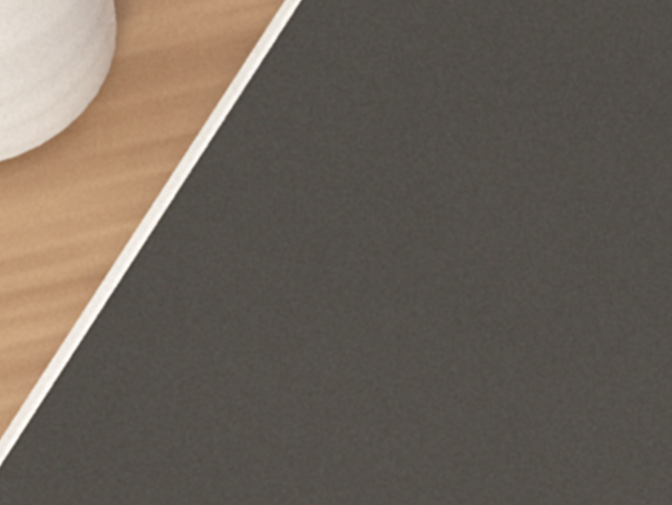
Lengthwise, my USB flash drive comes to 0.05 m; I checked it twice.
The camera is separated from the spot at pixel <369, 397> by 0.57 m.
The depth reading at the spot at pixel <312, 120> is 0.59 m.
